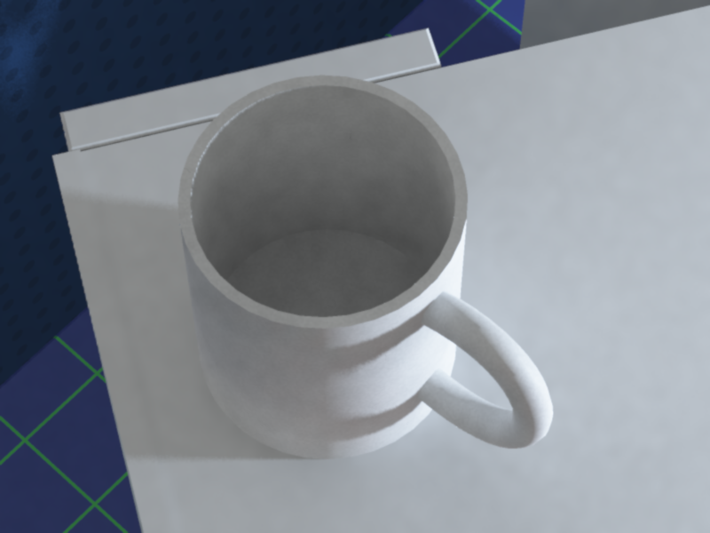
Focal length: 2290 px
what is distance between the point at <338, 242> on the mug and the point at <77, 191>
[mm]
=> 77mm.
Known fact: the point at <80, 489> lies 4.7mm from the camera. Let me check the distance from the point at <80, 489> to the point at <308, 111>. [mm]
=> 481mm.
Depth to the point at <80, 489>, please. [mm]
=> It looks closer to 1032mm, so I'd double-check that 4.7mm.
